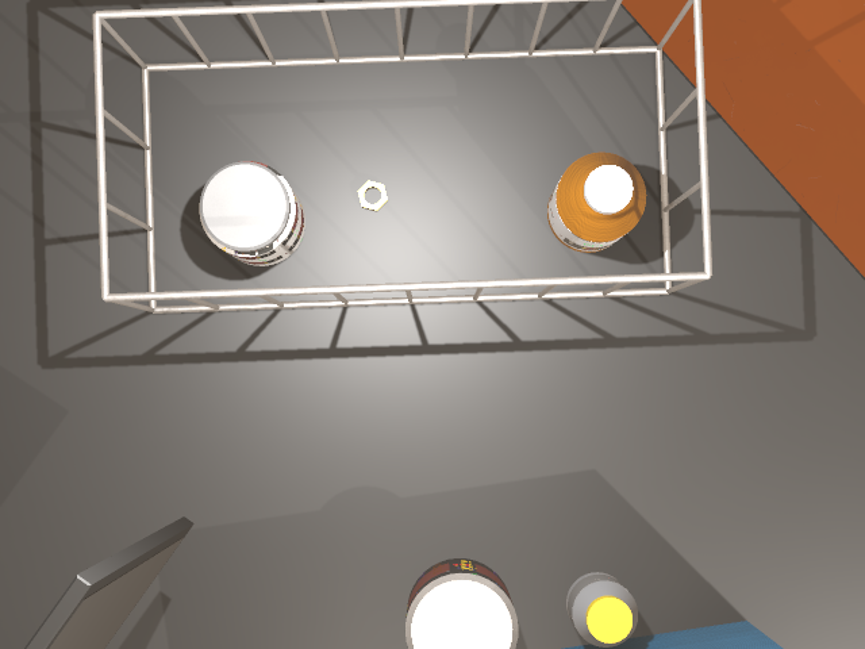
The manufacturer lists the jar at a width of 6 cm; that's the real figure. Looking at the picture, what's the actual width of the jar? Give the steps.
Physical size ≈ 6.0 cm (given)
No estimate is needed, so the answer is 6.0 cm.
